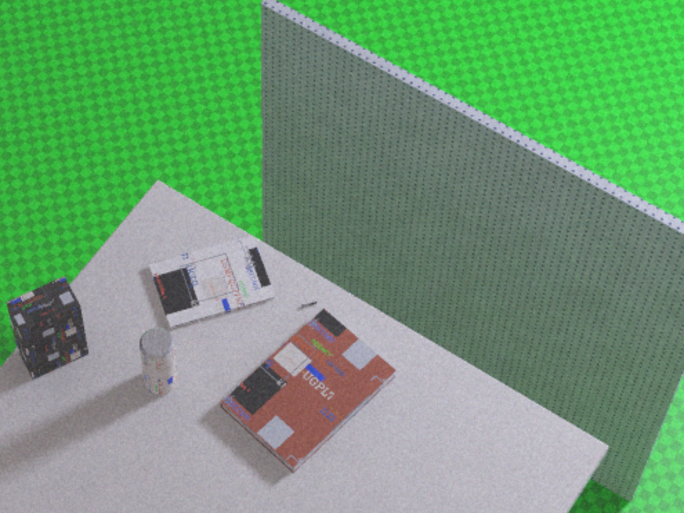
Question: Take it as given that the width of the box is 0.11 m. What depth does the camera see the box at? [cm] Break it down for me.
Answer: Physical size = 11.0 cm (from the question)
Edges: (16, 342), (80, 313)
Size in pixels = √((80 - 16)² + (342 - 313)²) = 70 px
Focal length ≈ 1970 px
Depth = focal length × physical size / size in pixels = 1970 × 11.0 / 70 = 309.6 cm
